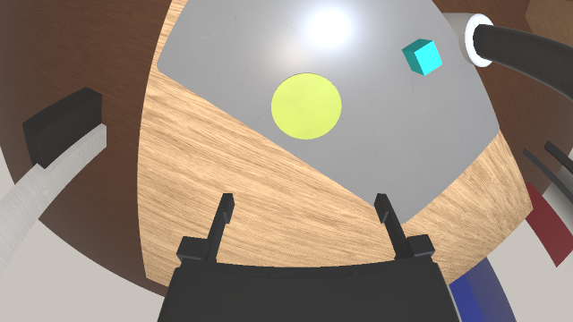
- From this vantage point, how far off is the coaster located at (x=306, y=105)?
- Approx. 28.8 cm.
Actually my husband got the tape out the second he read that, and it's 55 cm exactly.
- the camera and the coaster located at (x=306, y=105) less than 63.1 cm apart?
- Yes.
